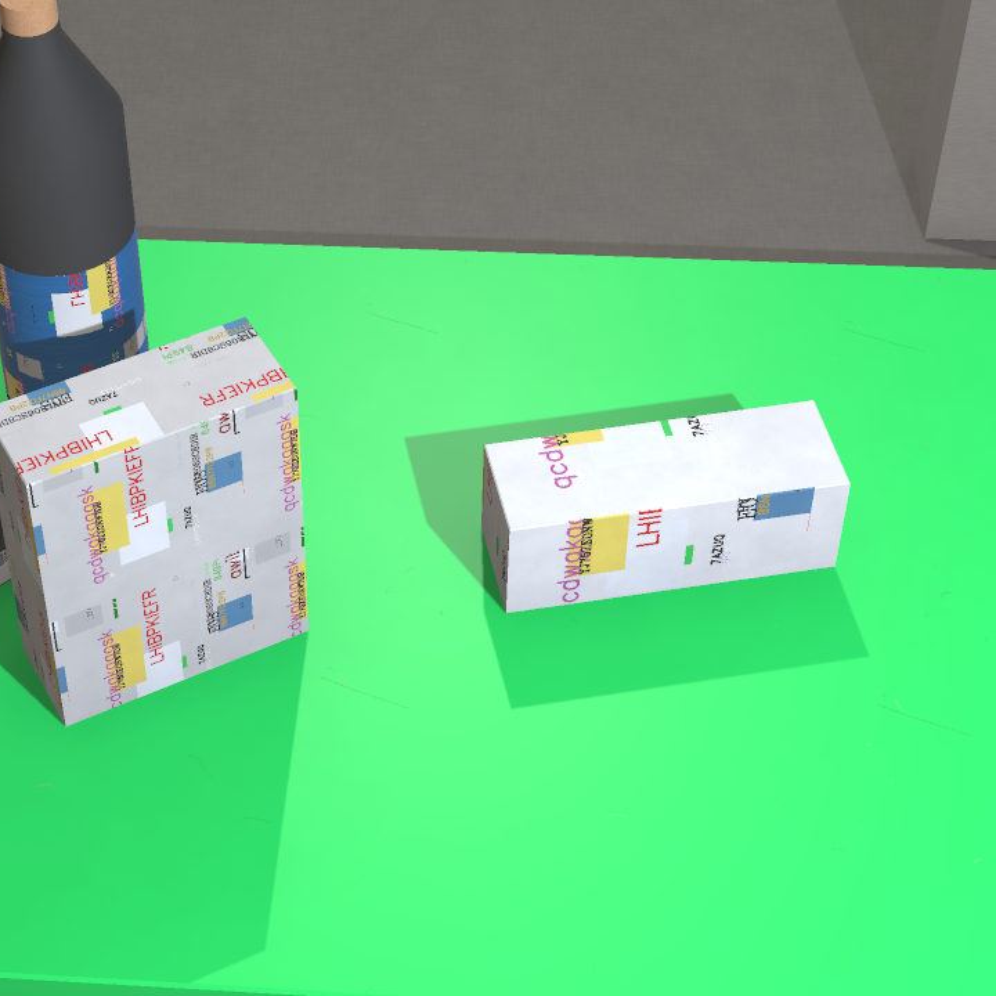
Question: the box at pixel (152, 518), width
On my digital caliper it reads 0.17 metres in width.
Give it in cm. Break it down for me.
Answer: Actual span = 17.0 cm (as stated)
So the width is 17.0 cm.
